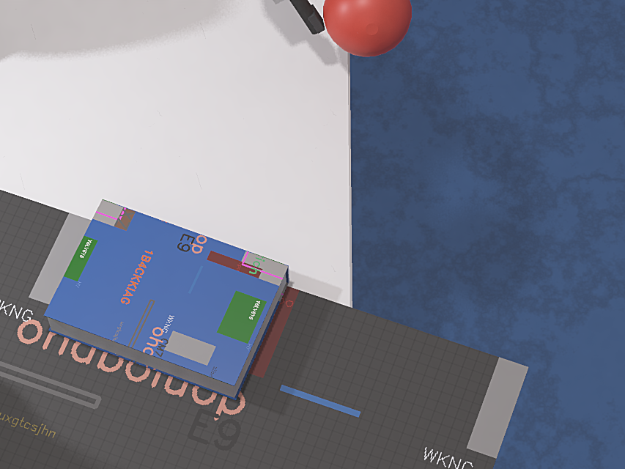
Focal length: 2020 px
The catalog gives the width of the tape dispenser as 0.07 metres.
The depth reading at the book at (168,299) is 1.71 metres.
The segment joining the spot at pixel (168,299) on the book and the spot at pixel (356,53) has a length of 0.27 metres.
